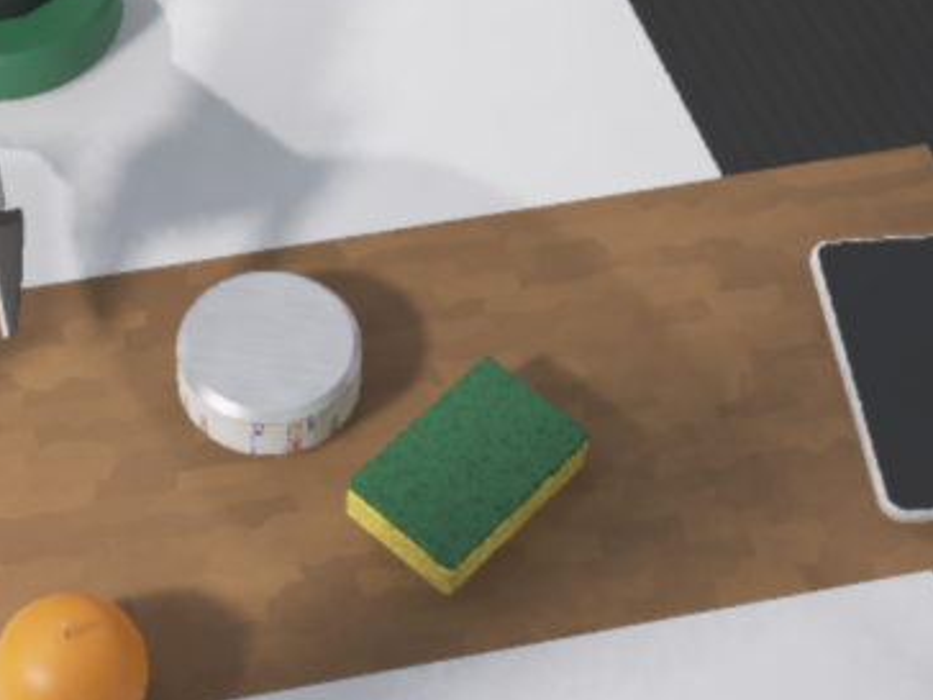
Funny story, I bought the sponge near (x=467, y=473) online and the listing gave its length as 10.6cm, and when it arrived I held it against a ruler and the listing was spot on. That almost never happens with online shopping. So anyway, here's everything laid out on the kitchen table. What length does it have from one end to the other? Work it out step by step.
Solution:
Actual size ≈ 10.6 cm (your figure)
So the length is 10.6 cm.
